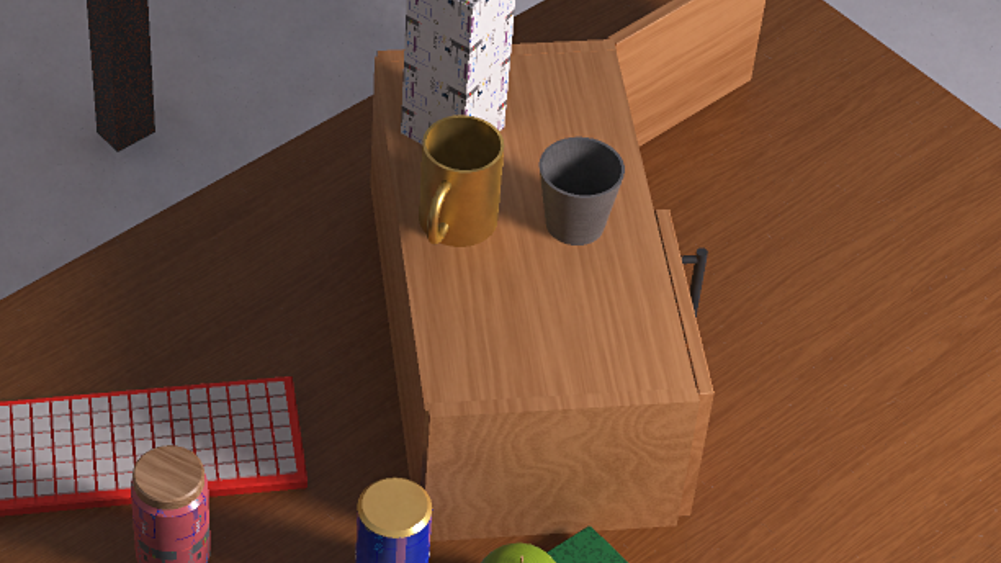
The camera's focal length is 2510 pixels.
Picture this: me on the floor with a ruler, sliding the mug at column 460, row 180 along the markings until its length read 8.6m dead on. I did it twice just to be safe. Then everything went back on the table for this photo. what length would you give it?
Roughly 0.12m. The 8.6m figure must have the wrong number or unit.

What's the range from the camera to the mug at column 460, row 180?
About 2.28m.

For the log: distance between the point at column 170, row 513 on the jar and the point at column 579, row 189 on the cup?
About 0.5m.

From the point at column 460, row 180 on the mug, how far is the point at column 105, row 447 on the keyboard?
About 0.43m.

